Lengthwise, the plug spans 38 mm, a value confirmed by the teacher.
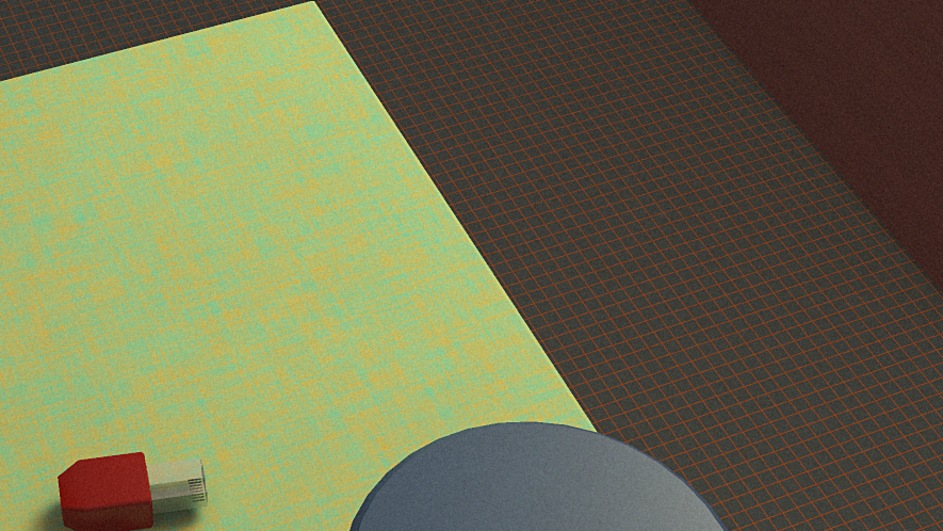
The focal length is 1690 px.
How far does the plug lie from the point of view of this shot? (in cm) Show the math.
Real size ≈ 3.8 cm (given)
Edges: (61, 501), (205, 481)
Size in the image = √((205 − 61)² + (501 − 481)²) = 145 px
Depth = focal length × real size ÷ size in the image = 1690 × 3.8 ÷ 145 = 44.3 cm
